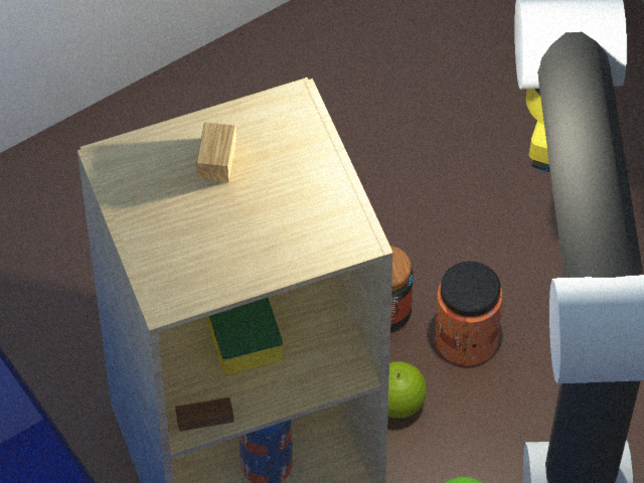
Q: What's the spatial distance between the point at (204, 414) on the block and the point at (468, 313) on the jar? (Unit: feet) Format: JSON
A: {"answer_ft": 1.3}
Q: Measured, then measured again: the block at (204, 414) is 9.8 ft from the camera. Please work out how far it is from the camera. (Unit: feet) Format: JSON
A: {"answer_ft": 9.8}
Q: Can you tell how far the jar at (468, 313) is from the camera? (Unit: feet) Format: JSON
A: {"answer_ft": 10.7}
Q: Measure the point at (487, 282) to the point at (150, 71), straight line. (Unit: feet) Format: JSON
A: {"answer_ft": 1.9}
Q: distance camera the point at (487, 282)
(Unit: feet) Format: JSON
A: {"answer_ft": 10.7}
